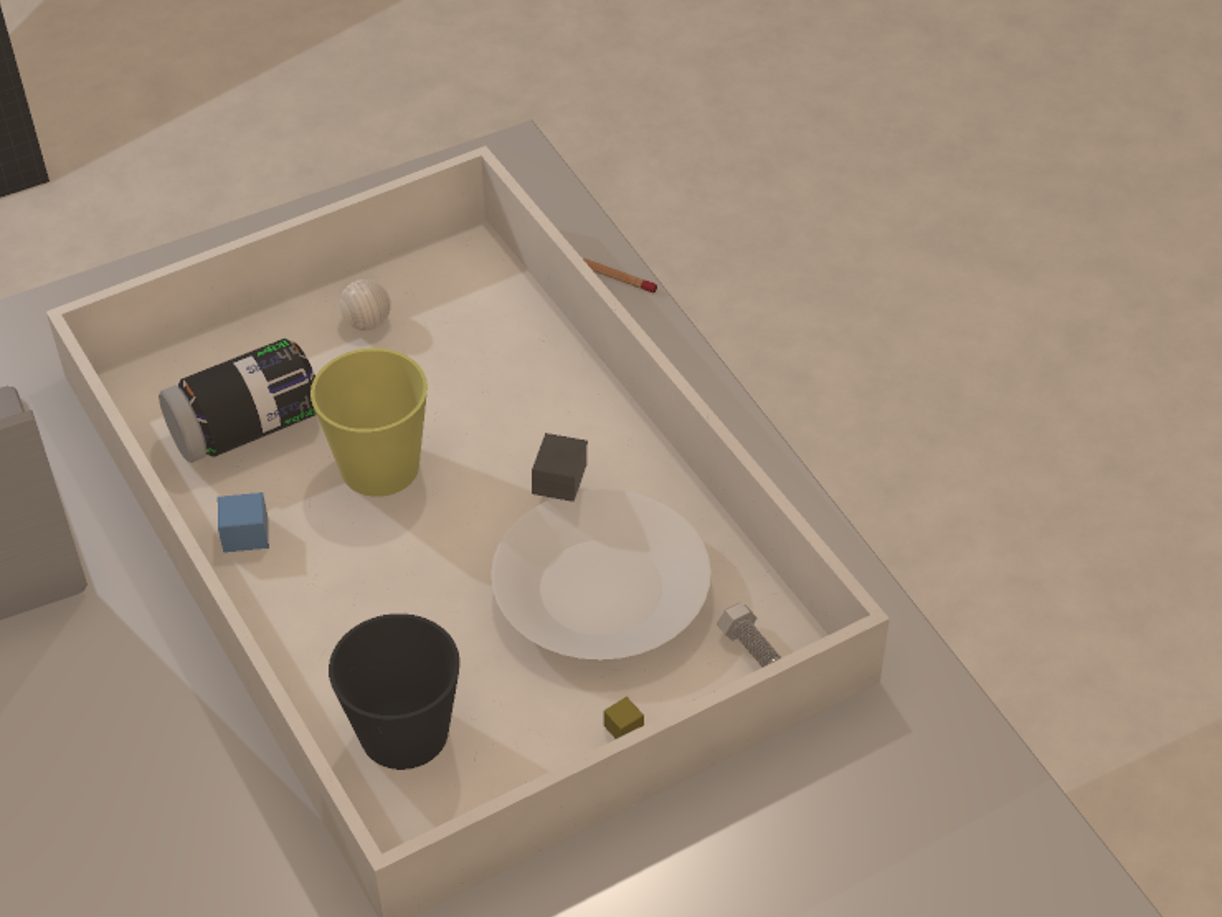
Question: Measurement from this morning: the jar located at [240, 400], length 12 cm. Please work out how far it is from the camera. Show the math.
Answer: True size ≈ 12.0 cm, as given
Edges: (168, 429), (313, 371)
Size in pixels = sqrt((313 - 168)^2 + (429 - 371)^2) = 156 px
Focal length ≈ 2080 px
Distance from the camera = focal length * true size / size in pixels = 2080 * 12.0 / 156 = 160.0 cm
